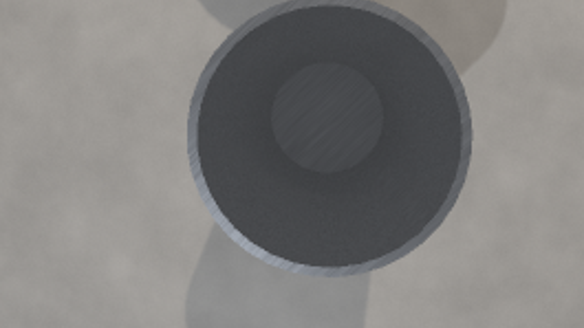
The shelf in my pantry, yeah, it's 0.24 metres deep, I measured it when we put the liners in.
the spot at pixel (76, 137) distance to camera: 0.26 metres
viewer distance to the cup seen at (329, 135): 0.25 metres
